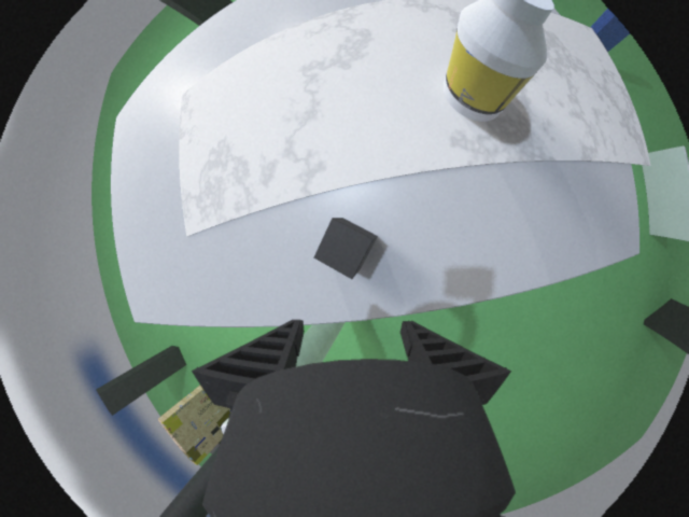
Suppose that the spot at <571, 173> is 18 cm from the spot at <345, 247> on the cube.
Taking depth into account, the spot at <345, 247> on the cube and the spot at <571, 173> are 18 cm apart.
